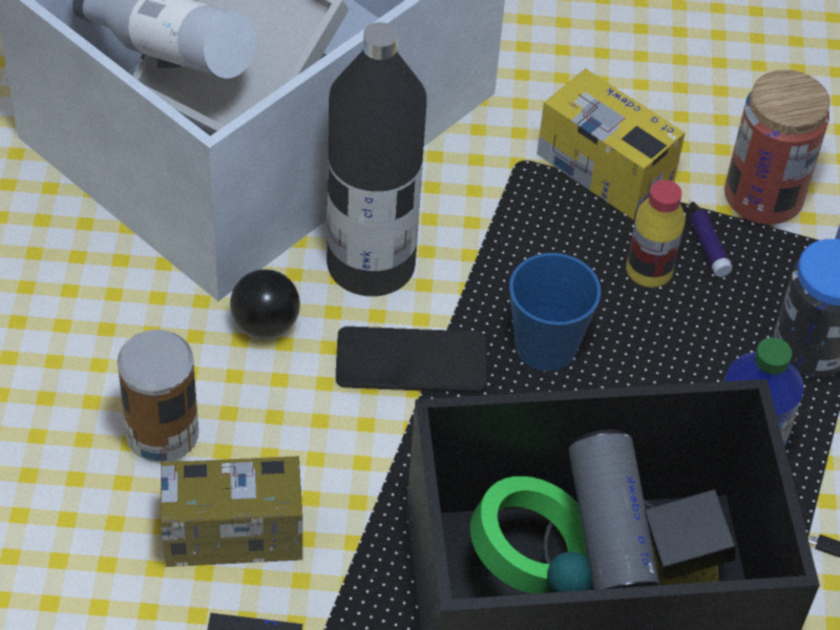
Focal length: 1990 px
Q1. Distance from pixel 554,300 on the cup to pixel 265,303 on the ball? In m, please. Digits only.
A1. 0.28

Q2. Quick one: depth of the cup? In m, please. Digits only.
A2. 1.9

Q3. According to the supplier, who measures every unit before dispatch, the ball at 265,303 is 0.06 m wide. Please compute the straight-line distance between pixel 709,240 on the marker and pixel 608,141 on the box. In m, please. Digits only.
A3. 0.13

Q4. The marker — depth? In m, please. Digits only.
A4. 1.83

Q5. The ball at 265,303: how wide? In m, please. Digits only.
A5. 0.06

